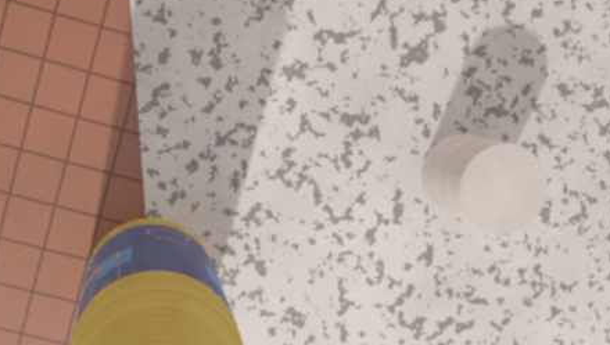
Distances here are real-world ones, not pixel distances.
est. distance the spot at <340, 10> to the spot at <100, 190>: 120 mm
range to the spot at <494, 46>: 395 mm
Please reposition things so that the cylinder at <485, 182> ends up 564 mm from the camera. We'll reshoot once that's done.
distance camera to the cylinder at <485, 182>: 351 mm
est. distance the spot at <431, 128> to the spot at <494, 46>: 42 mm
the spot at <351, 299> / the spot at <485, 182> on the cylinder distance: 82 mm
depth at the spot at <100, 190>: 374 mm
